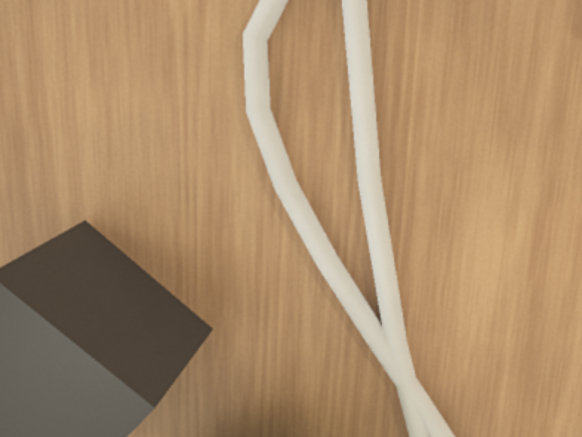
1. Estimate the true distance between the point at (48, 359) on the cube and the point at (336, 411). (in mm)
The distance is about 86 millimetres.
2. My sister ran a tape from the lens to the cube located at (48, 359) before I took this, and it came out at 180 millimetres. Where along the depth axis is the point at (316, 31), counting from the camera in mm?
195 millimetres from the camera.
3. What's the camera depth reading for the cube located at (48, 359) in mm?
The camera is 180 millimetres from the cube located at (48, 359).
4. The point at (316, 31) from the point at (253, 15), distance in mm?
I get 16 millimetres.
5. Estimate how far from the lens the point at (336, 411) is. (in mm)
That's 222 millimetres.
